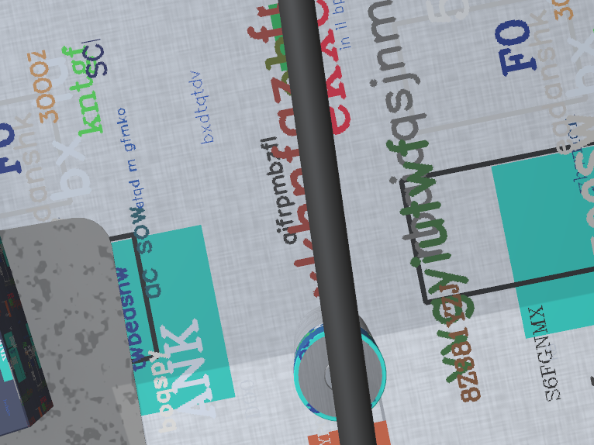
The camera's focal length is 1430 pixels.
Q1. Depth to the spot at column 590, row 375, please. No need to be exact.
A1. 75 centimeters

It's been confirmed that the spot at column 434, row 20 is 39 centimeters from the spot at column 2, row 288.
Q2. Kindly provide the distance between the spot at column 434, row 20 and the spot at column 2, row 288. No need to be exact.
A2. 39 centimeters

